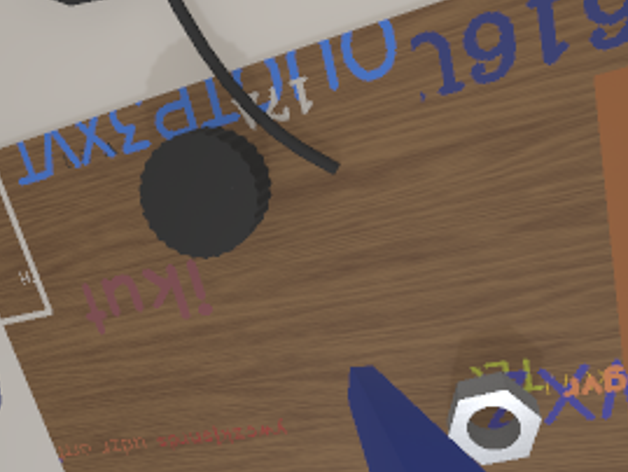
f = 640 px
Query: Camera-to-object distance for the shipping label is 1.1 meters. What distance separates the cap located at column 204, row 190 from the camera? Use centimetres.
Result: About 25.6 cm
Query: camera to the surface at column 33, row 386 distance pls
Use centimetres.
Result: About 32.4 cm
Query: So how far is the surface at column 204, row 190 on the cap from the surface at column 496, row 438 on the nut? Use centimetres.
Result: About 16.2 cm
